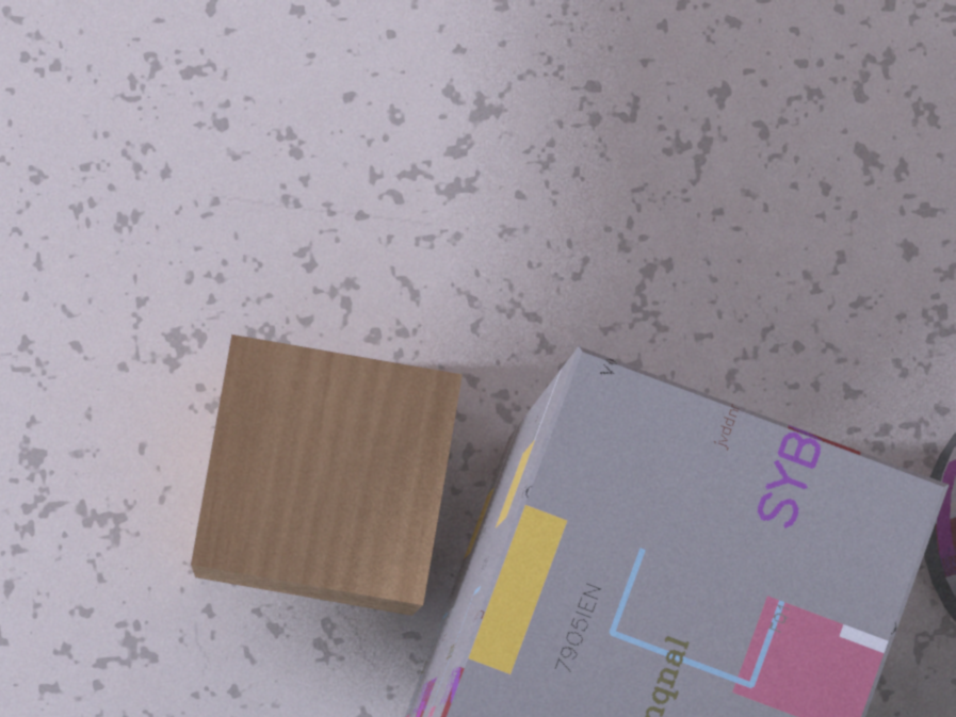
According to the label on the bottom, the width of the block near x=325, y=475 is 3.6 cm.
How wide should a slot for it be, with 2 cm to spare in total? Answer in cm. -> 5.6 cm
